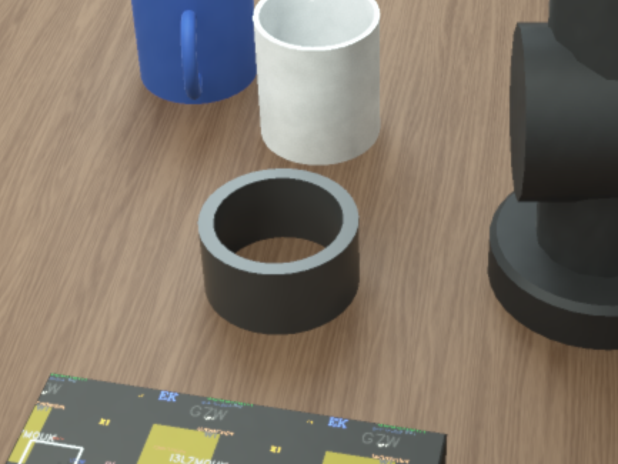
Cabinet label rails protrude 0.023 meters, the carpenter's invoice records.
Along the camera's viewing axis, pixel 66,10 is 1.13 meters out.
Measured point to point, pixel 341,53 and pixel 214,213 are 0.14 meters apart.
